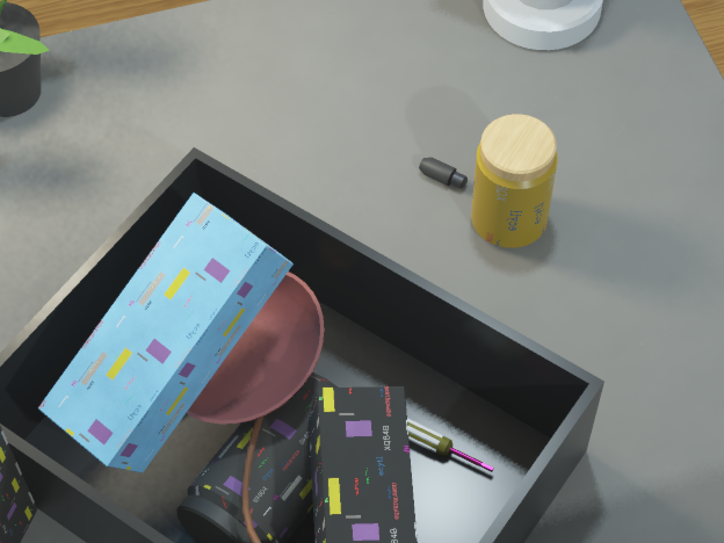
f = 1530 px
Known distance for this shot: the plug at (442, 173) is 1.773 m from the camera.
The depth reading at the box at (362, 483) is 1.382 m.
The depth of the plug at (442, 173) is 1.773 m.
